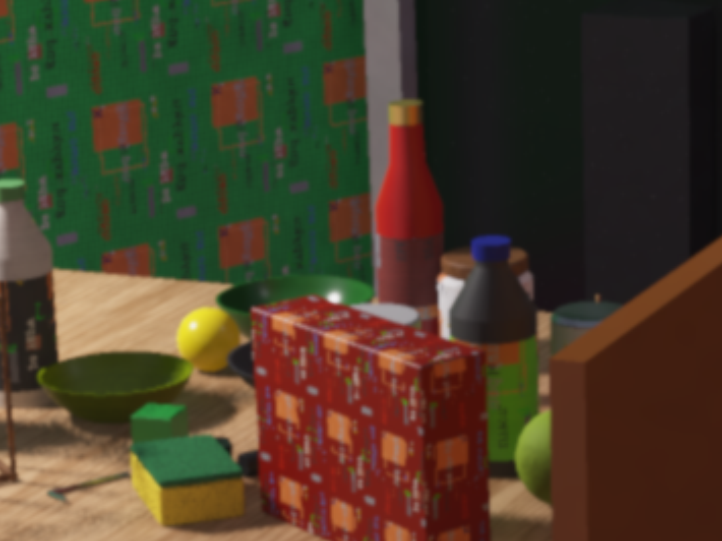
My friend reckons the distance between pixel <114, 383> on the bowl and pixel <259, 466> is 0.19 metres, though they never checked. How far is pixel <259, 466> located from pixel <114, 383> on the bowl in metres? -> 0.35 metres
